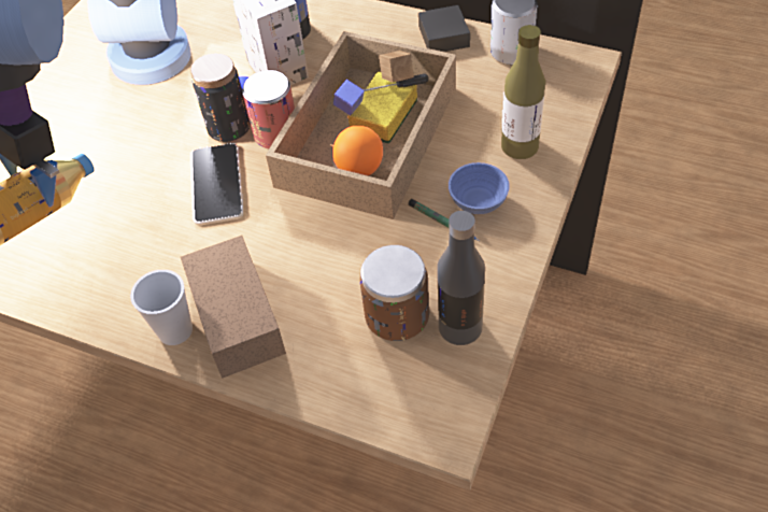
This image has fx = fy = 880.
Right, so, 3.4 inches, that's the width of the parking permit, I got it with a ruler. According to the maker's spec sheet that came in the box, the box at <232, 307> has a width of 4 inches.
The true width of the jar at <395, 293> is 4 inches.
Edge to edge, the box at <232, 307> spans 4 inches.
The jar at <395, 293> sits 50 inches from the camera.
